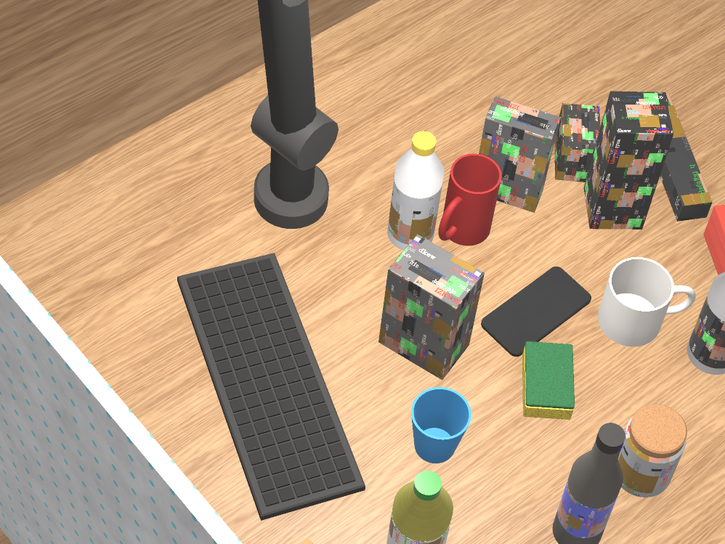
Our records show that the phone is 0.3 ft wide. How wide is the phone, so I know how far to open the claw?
0.3 ft
